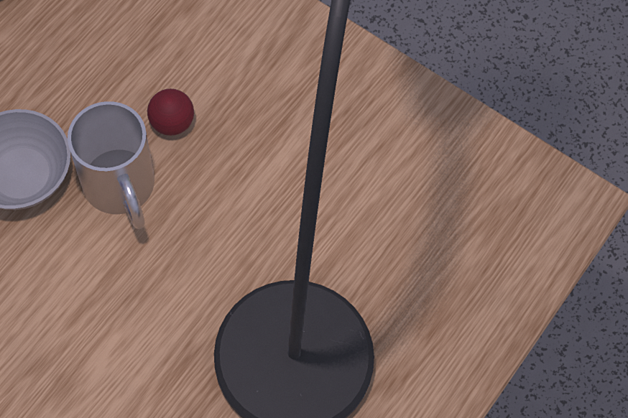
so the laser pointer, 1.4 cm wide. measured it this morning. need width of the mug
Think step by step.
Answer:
Depth ≈ 102.0 cm
Edges: (78, 173), (151, 159)
Apparent span = √((151 − 78)² + (173 − 159)²) = 74 px
Focal length ≈ 1200 px
Physical span = depth × apparent span / focal length = 102.0 × 74 / 1200 = 6.3 cm
